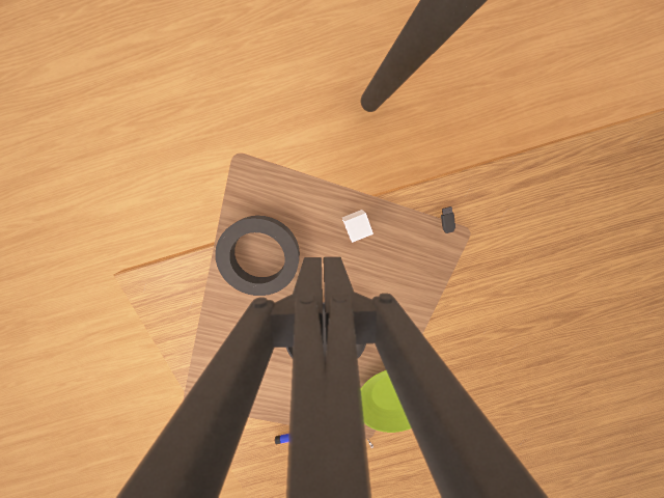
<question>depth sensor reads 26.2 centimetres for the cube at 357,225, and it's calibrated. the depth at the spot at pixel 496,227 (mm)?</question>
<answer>298</answer>
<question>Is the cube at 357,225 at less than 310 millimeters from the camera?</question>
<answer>yes</answer>
